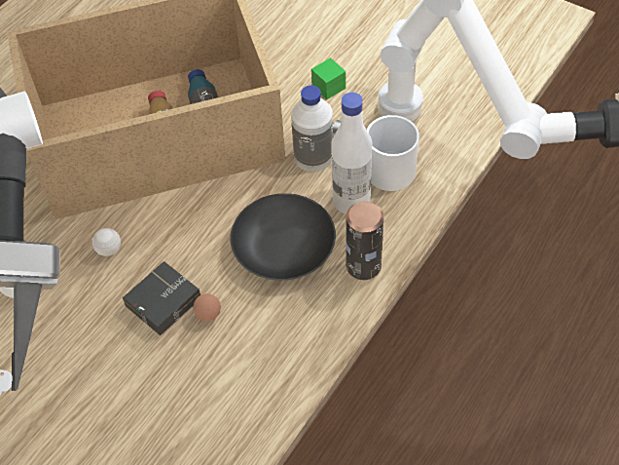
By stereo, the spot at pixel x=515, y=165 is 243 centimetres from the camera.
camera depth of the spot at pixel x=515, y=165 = 243 centimetres.
